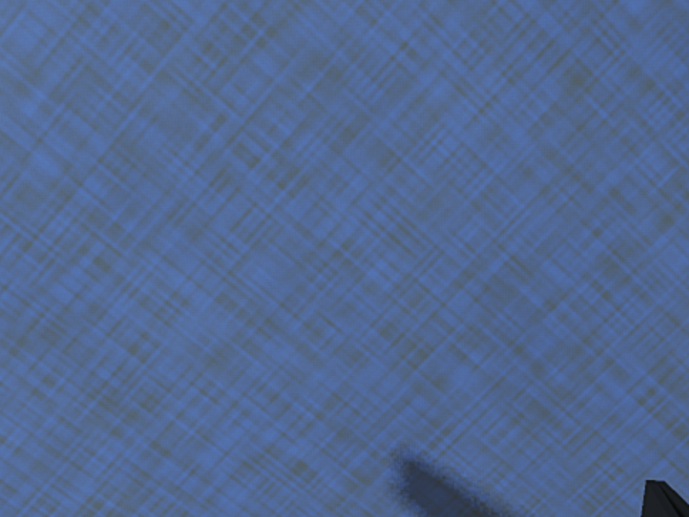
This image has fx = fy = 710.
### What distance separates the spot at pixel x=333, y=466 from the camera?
around 21.4 centimeters

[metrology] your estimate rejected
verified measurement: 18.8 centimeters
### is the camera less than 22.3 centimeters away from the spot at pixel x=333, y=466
yes

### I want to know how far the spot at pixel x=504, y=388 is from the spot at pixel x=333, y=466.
around 4.9 centimeters

